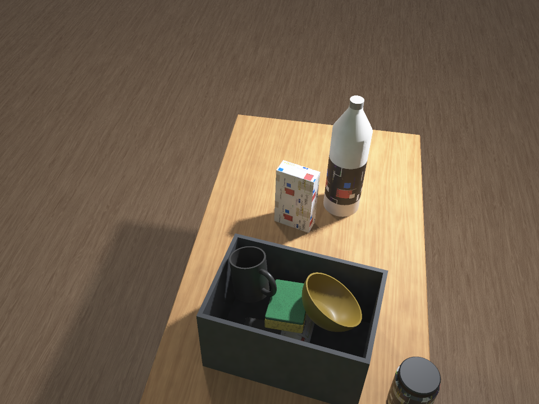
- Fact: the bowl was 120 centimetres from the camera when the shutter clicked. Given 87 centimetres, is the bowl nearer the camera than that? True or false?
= False.
